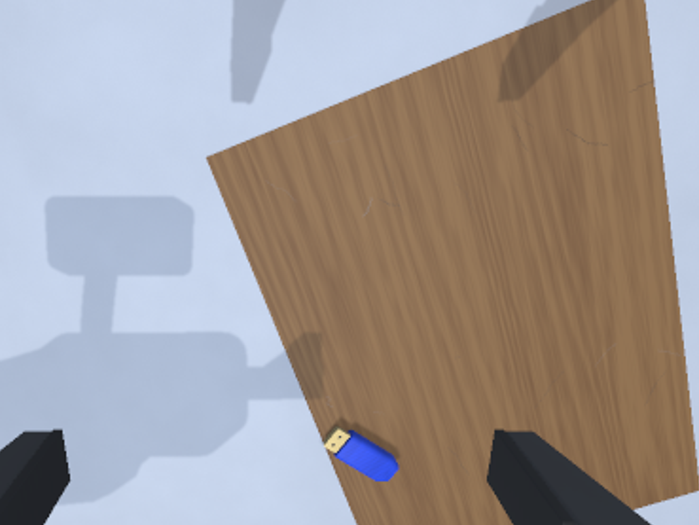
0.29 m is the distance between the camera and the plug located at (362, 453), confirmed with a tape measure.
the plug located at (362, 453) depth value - 0.29 m
